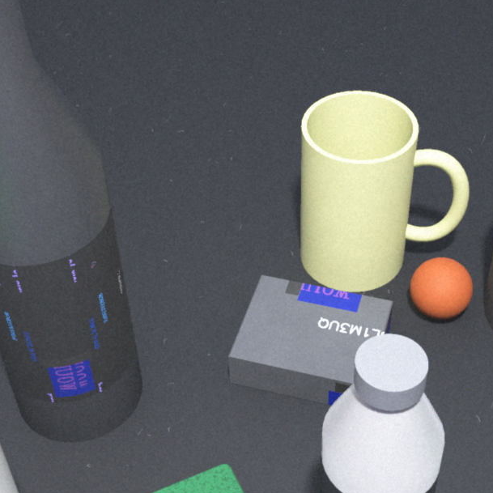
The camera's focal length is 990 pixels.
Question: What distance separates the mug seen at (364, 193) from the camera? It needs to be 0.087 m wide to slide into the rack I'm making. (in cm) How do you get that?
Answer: Actual size ~ 10.5 cm
Opposite edges: (301, 191), (469, 192)
Size in the image = sqrt((469 - 301)**2 + (192 - 191)**2) = 168 px
Depth = focal length * actual size / size in the image = 990 * 10.5 / 168 = 61.9 cm
